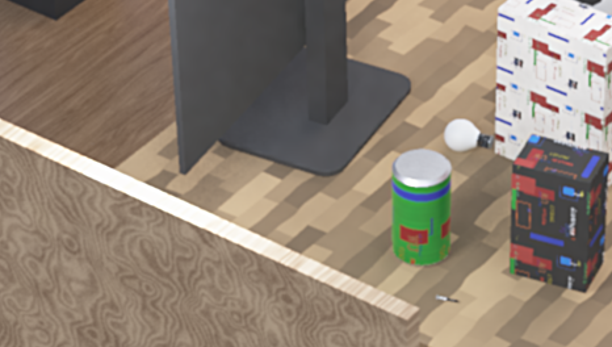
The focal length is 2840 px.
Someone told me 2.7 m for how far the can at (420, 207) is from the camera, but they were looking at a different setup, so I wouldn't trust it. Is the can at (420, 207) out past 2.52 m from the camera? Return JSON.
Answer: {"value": true}
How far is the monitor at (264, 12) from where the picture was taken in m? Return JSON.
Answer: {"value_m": 3.23}
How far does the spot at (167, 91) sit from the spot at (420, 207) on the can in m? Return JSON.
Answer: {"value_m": 1.91}
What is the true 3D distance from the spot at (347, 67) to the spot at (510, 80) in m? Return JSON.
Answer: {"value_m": 0.22}
